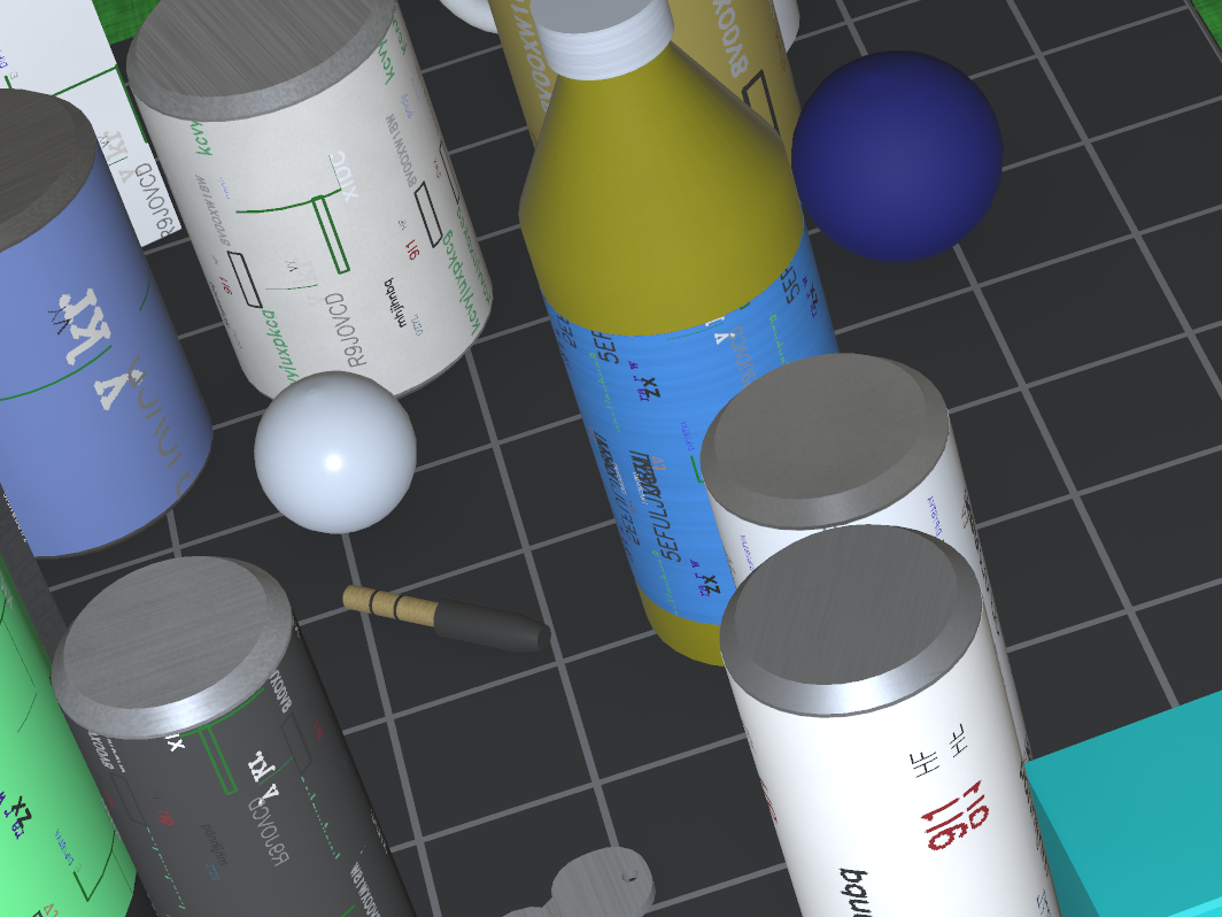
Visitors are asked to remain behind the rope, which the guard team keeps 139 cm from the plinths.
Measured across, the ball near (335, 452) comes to 4 cm.
